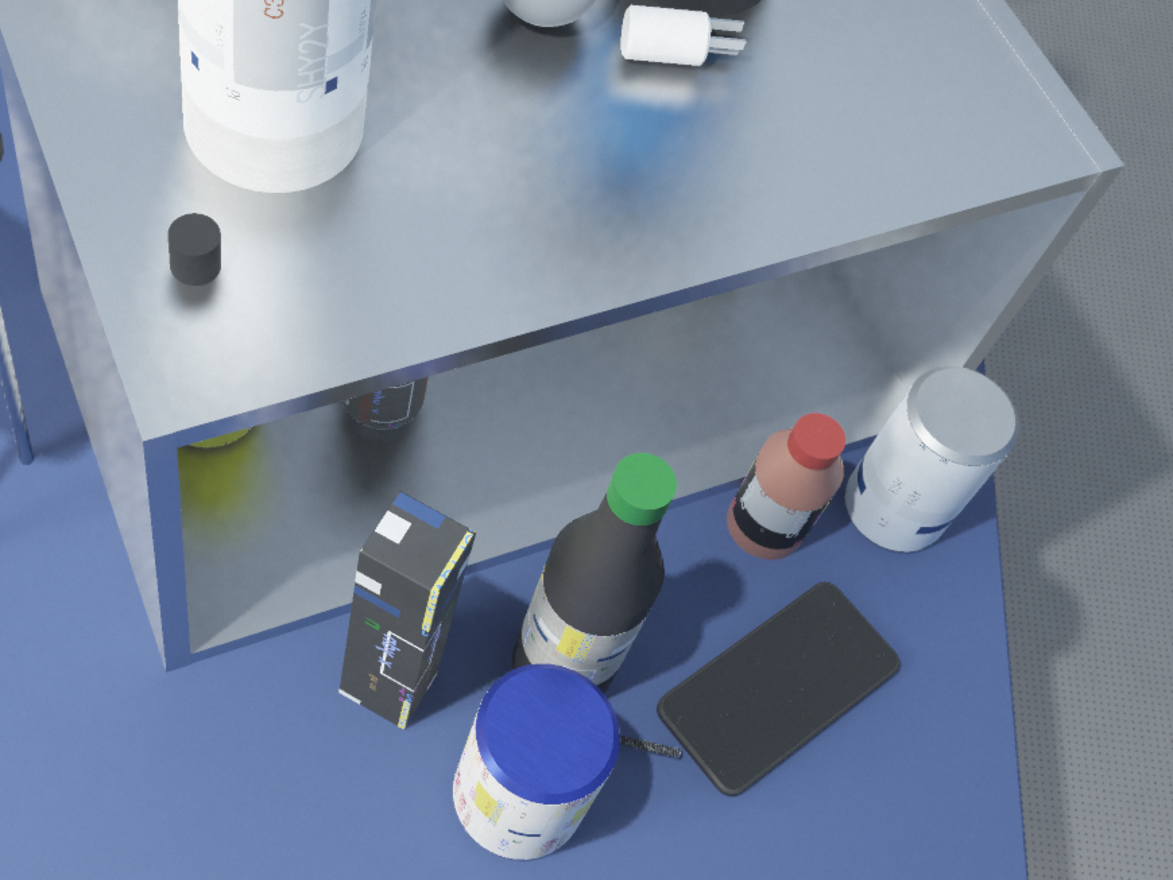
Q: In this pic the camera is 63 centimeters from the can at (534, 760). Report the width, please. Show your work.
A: Distance from the camera = 63.0 cm (as stated)
Endpoints: (468, 738), (602, 786)
Size in pixels = sqrt((602 - 468)**2 + (786 - 738)**2) = 142 px
Focal length ~ 1650 px
Actual size = distance from the camera * size in pixels / focal length = 63.0 * 142 / 1650 = 5.4 cm
